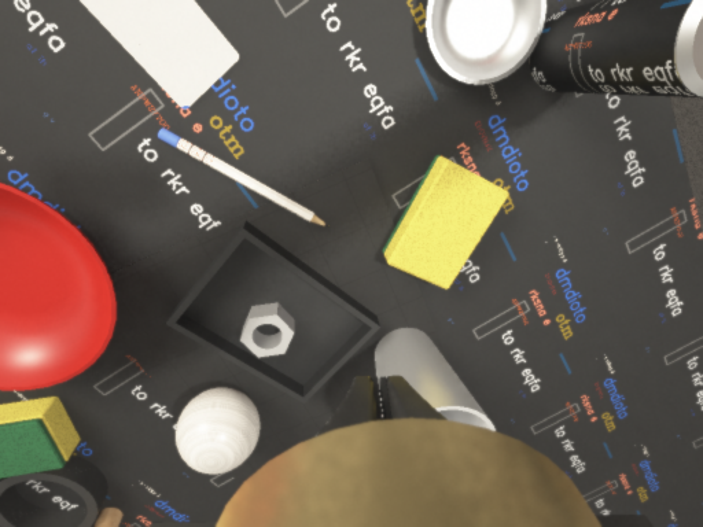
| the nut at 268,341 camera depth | 351 millimetres |
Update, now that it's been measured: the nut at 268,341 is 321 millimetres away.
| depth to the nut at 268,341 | 321 millimetres |
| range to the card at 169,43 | 243 millimetres |
